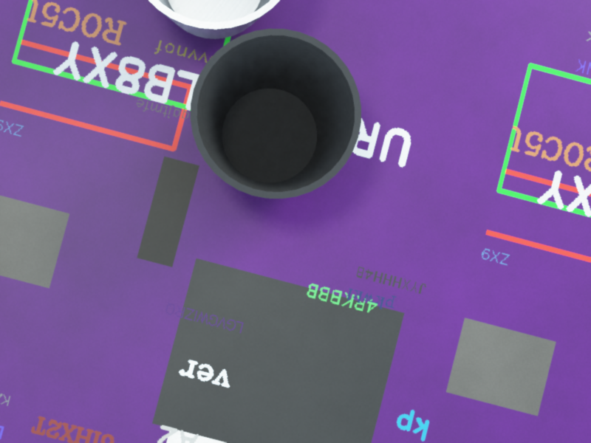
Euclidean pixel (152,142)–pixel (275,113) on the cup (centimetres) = 6.3
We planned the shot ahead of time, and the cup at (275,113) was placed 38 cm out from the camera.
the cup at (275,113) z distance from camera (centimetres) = 38
